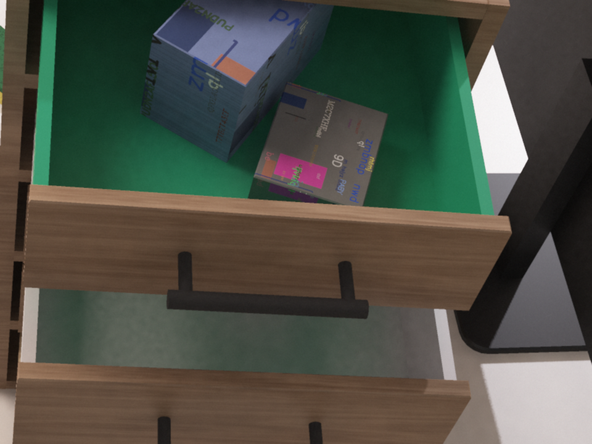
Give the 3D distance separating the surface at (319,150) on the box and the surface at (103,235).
0.168m.
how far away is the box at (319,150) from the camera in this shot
0.855m.
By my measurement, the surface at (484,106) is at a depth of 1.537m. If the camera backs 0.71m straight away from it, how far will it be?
2.247m.
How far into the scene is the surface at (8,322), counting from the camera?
1.123m.
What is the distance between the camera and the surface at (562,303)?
1.381m.
